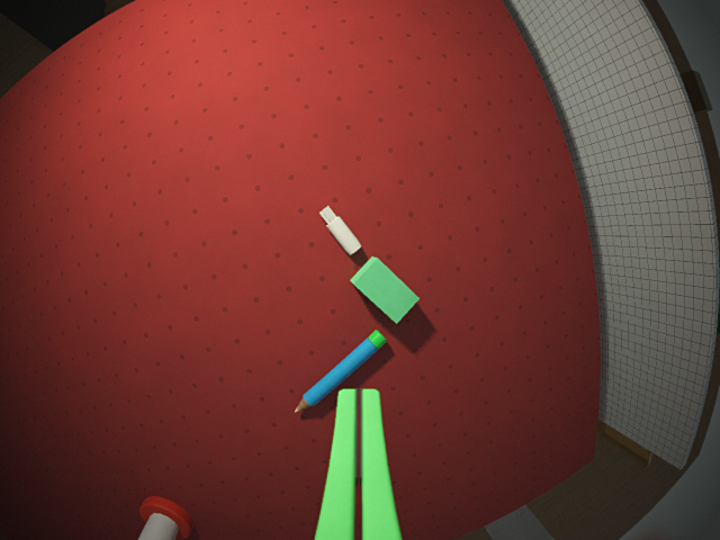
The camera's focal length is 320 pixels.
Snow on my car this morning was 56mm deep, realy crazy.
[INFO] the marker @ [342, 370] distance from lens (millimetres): 328
